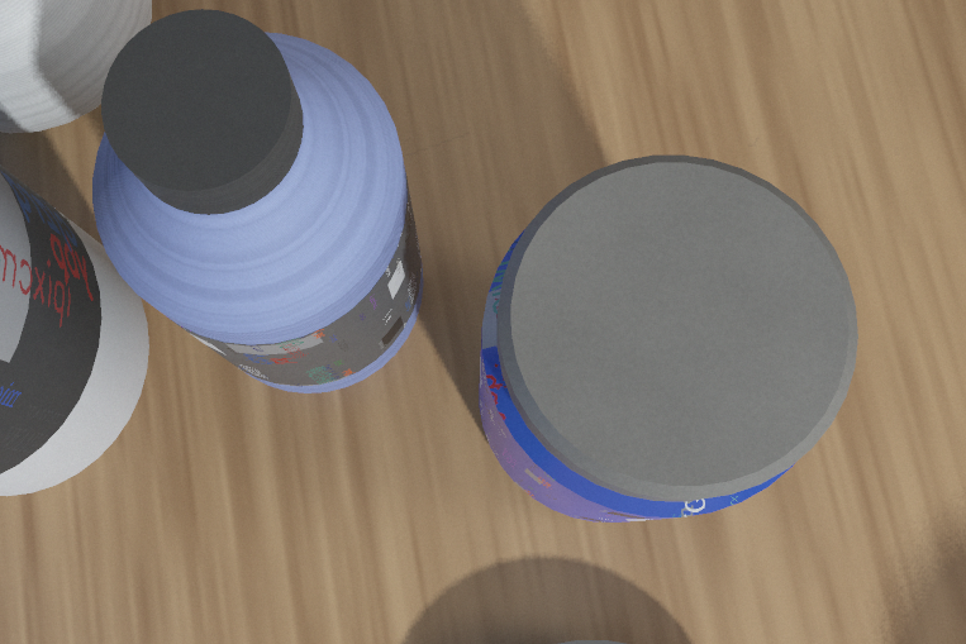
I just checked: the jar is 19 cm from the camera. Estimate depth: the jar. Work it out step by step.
Depth = 19.0 cm (from the question)
There's nothing to calculate: the depth is 19.0 cm.
